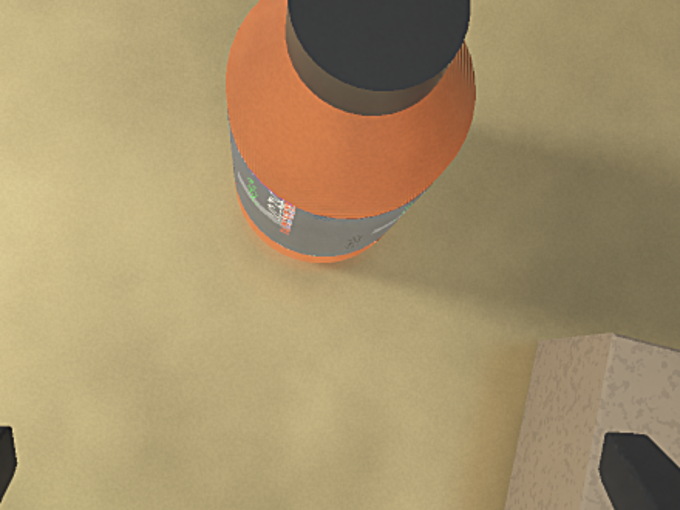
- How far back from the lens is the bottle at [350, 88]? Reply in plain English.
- 0.133 meters.
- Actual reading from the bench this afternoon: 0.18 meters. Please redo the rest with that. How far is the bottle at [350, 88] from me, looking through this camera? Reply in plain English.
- 0.18 meters.
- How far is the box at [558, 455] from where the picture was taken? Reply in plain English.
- That's 0.295 meters.
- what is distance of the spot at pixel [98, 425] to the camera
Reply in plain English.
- 0.326 meters.
